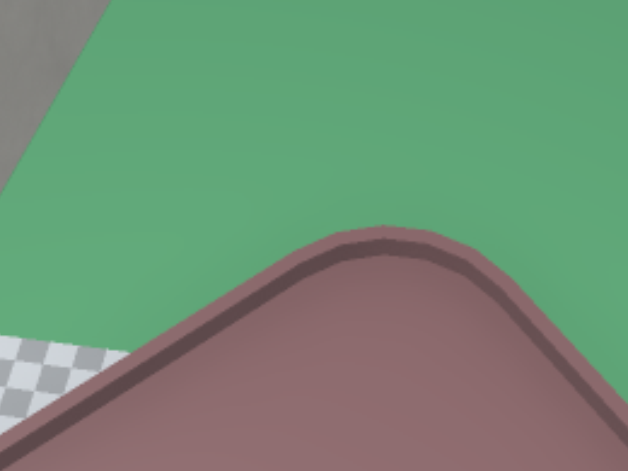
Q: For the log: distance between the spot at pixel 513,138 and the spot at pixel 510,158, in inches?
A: Roughly 0.4 inches
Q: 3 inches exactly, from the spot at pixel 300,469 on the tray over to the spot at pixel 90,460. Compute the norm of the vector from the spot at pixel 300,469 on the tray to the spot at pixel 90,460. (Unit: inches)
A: 3 inches
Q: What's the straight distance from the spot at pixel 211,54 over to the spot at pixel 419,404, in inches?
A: Roughly 7.6 inches
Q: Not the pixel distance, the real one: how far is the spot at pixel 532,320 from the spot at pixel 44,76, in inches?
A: Roughly 30.9 inches
